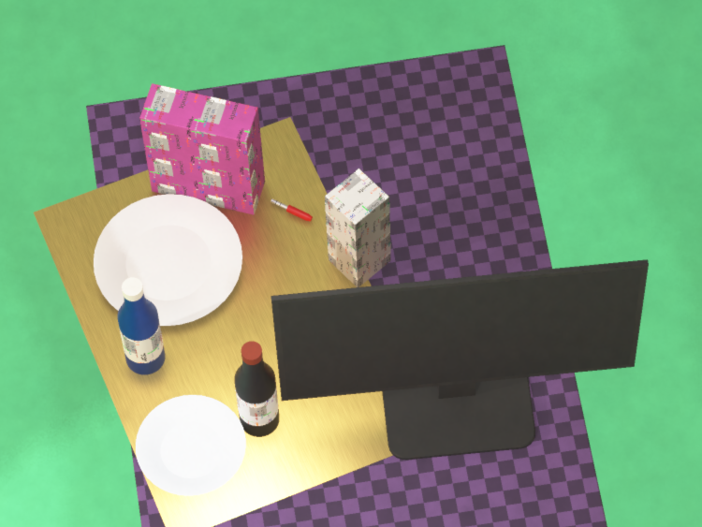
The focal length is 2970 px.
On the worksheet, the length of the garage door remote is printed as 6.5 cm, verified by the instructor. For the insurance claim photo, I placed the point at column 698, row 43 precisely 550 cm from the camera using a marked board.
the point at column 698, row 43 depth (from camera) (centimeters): 550
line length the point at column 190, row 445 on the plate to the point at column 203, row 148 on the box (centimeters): 45
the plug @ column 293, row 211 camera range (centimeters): 460
